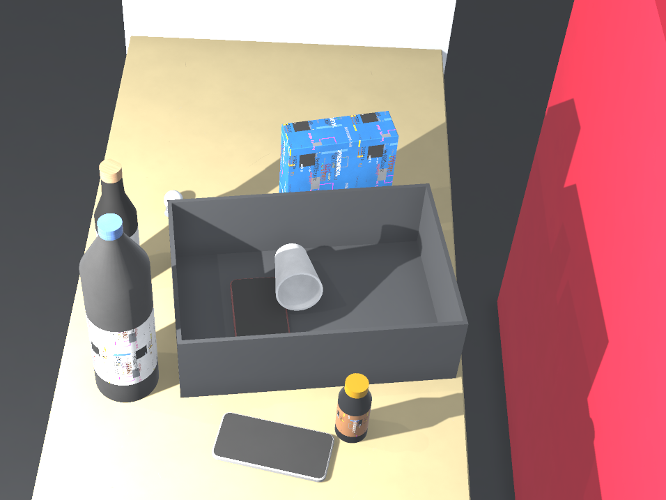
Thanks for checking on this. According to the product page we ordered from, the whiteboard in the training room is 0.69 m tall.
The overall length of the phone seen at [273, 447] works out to 0.15 m.
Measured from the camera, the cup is 1.75 m away.
